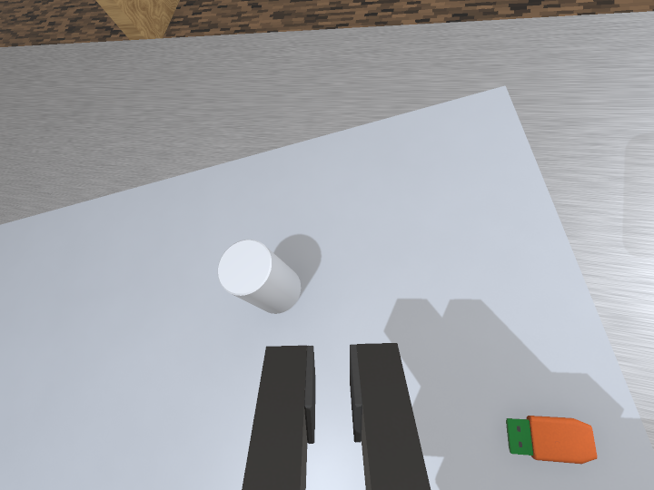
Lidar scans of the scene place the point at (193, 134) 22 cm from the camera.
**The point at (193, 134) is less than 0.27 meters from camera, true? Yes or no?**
Yes

